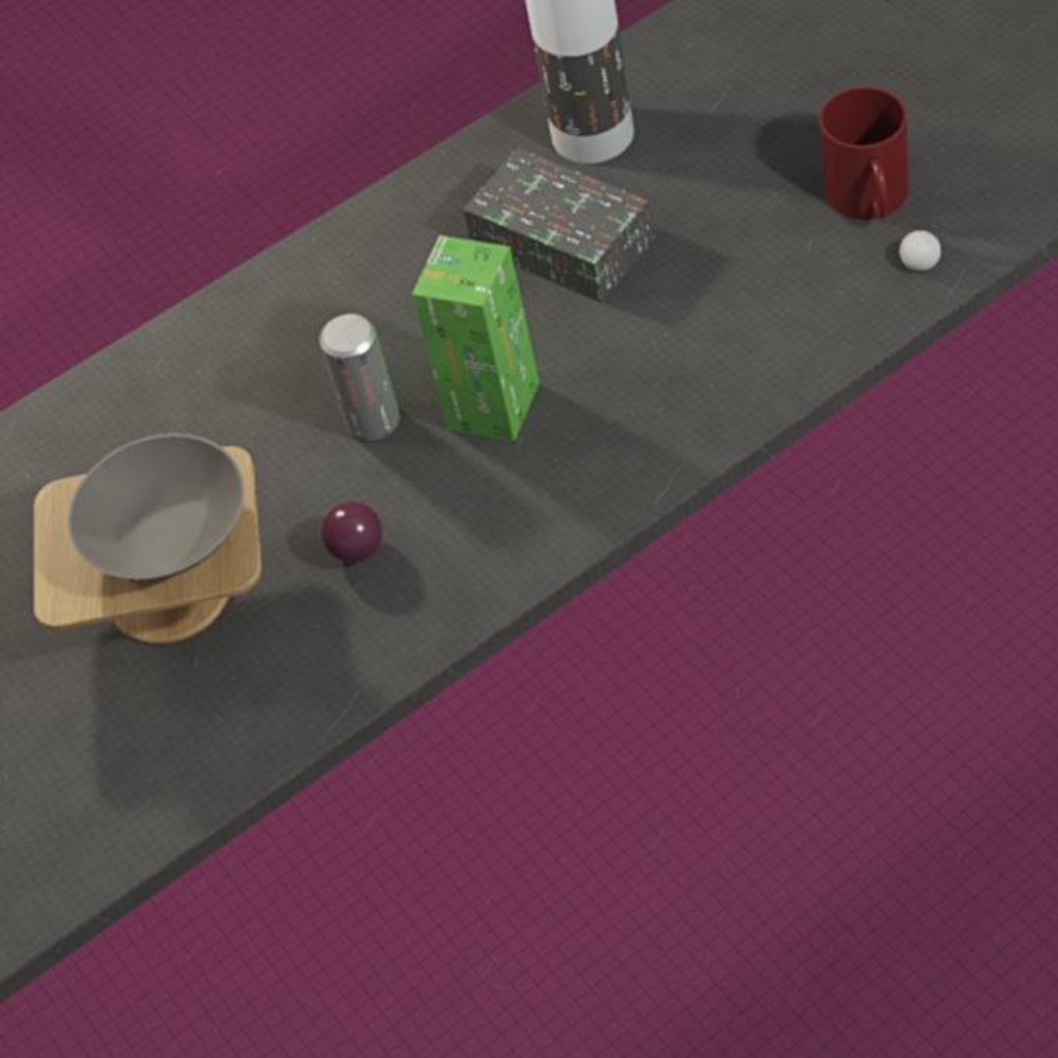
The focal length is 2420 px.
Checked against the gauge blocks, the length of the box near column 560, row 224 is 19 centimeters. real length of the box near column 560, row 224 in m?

0.19 m

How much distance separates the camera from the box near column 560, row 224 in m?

approx. 2.61 m

